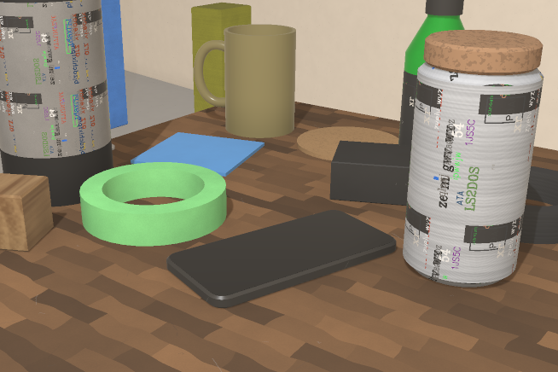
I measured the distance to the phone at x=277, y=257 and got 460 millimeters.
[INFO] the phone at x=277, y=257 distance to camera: 460 millimeters
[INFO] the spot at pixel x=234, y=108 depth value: 718 millimeters
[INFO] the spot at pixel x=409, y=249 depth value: 455 millimeters
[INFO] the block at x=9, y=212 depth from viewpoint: 470 millimeters
